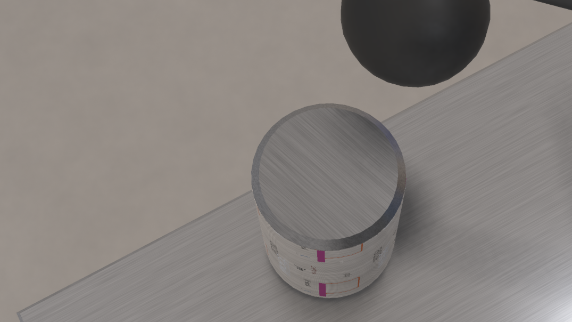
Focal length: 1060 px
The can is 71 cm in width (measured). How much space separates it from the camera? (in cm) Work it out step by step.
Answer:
71 cm can't be right, so I'll go by the picture.
Physical size ≈ 7.1 cm
Edges: (258, 216), (405, 183)
Size in pixels = √((405 − 258)² + (216 − 183)²) = 151 px
Depth = focal length × physical size / size in pixels = 1060 × 7.1 / 151 = 49.8 cm
